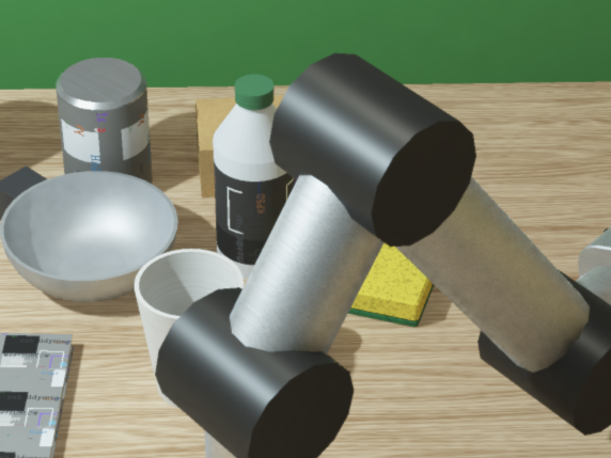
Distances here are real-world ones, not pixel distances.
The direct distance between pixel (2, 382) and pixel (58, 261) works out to 15.6 cm.
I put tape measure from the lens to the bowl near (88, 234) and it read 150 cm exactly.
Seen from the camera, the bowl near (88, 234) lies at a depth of 150 cm.
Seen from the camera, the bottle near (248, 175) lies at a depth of 140.2 cm.
